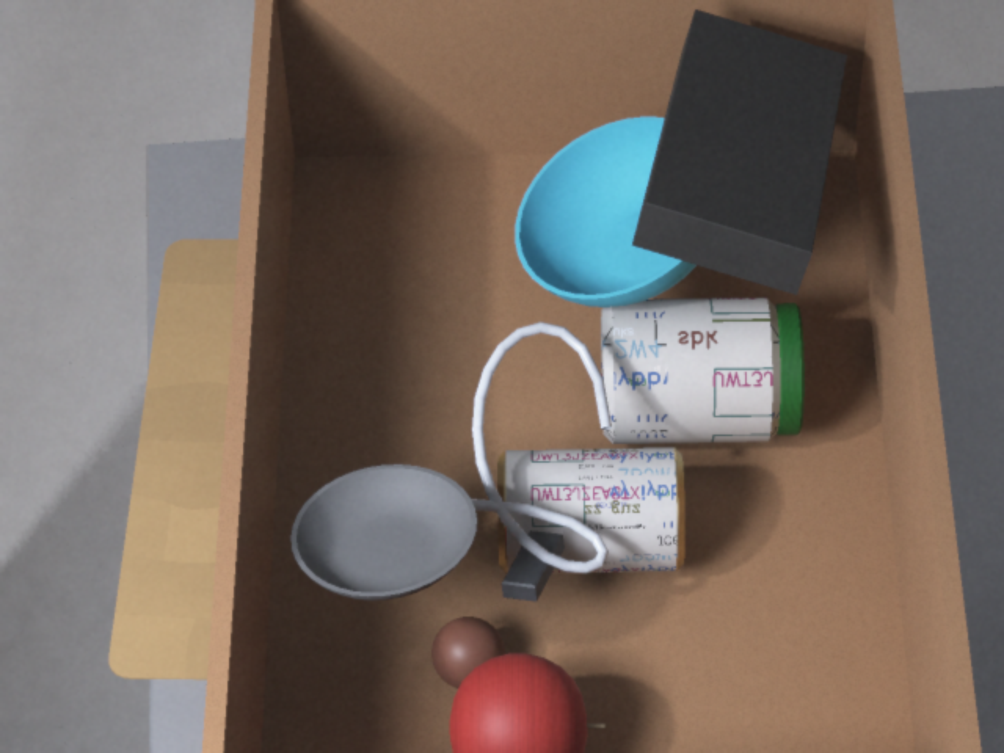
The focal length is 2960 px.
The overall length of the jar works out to 12 cm.
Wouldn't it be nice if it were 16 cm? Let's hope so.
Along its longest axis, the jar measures 12 cm.
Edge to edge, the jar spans 9 cm.
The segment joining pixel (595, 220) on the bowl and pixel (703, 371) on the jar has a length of 14 cm.
